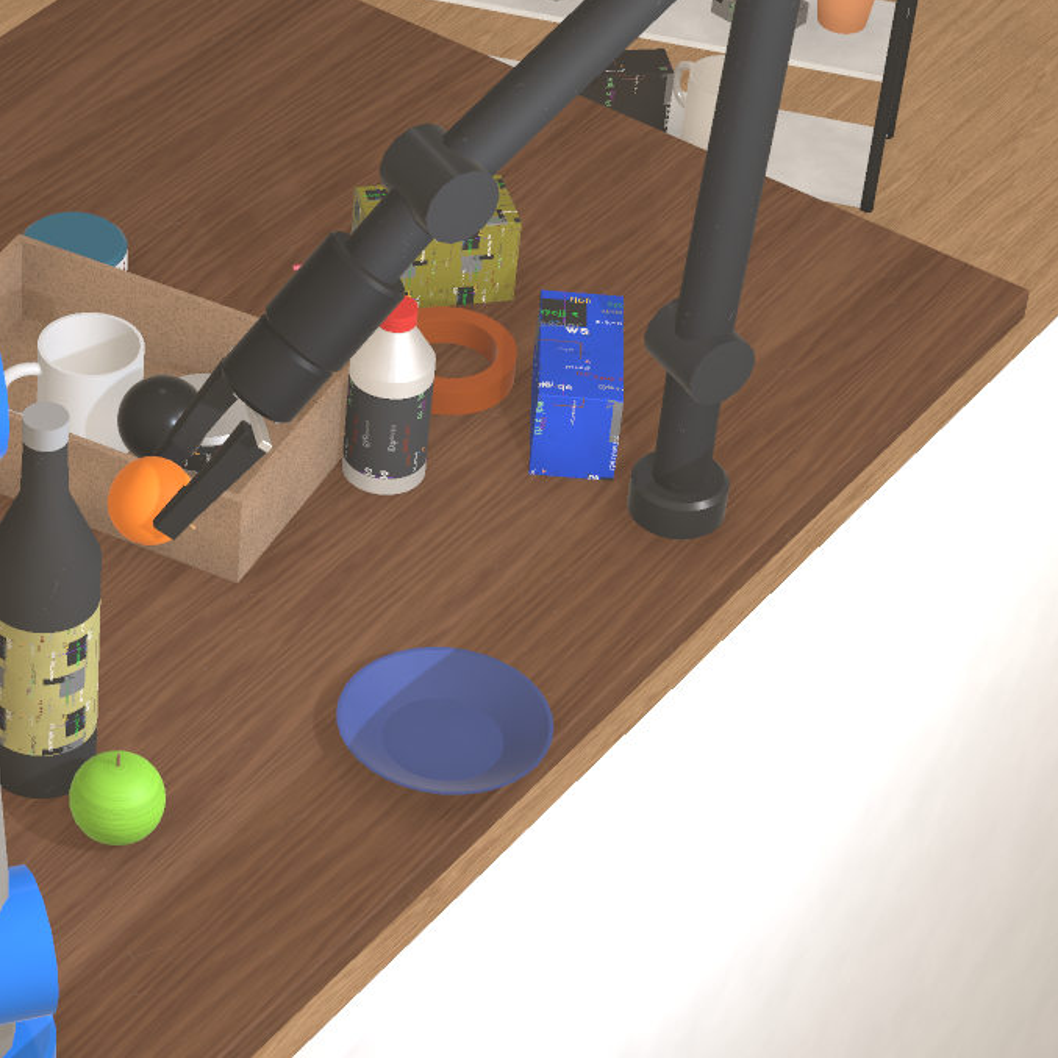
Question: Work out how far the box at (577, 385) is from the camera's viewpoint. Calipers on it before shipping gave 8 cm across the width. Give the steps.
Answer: Real size ≈ 8.0 cm, as given
Edges: (531, 384), (622, 387)
Apparent size = √((622 - 531)² + (387 - 384)²) = 91 px
Focal length ≈ 3960 px
Depth = focal length · real size / apparent size = 3960 · 8.0 / 91 = 348.1 cm
